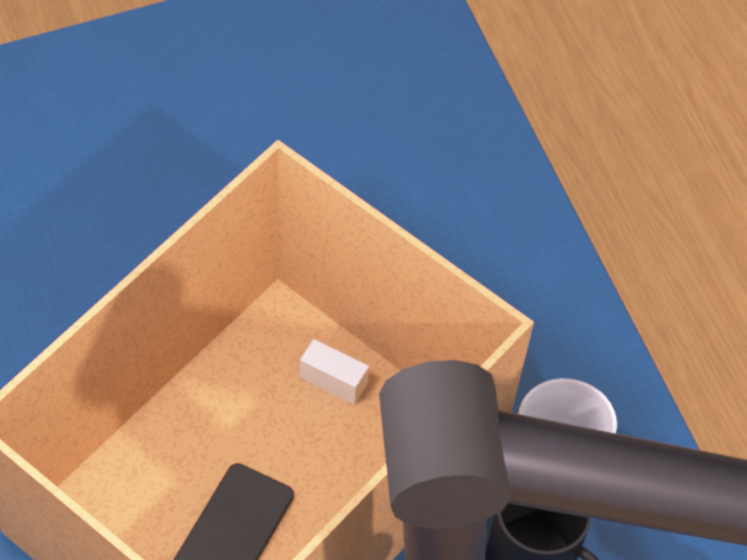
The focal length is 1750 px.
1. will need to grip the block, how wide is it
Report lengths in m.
about 0.04 m
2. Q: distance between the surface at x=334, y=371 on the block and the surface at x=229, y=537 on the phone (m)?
about 0.2 m
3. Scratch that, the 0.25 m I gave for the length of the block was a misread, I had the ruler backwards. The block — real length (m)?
about 0.07 m
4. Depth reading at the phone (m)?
about 1.68 m
